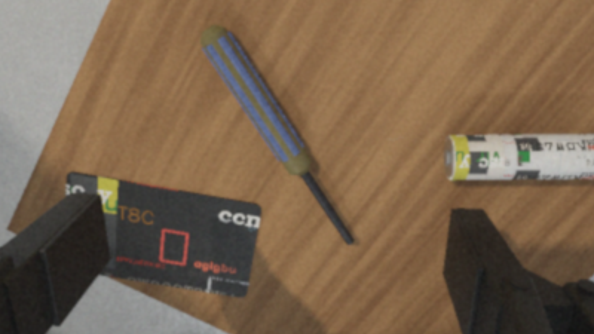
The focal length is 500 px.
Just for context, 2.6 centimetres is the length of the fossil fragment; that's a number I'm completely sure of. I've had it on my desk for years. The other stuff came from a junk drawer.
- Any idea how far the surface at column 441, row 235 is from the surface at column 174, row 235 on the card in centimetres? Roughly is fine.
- 12 centimetres
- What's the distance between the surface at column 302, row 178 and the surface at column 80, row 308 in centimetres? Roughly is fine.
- 13 centimetres
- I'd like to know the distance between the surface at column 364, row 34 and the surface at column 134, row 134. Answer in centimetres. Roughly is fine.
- 10 centimetres
